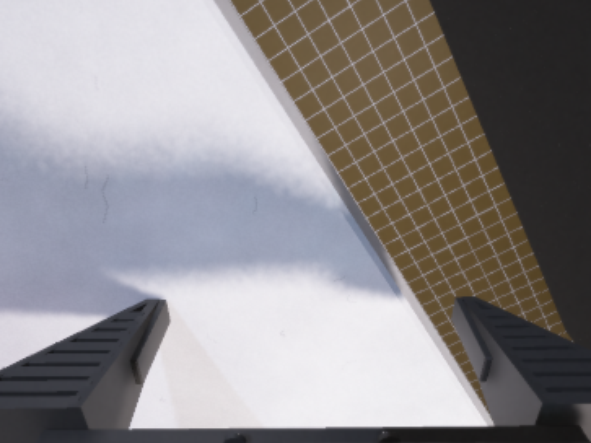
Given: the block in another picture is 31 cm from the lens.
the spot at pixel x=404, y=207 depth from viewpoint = 103 cm
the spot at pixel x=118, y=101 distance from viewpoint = 12 cm
